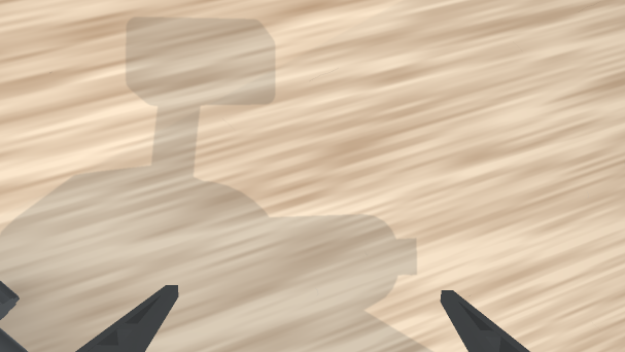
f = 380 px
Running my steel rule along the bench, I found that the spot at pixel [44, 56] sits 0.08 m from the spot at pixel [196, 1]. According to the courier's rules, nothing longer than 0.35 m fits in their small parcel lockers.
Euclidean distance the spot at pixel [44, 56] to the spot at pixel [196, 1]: 0.08 m
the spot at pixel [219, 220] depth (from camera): 0.2 m
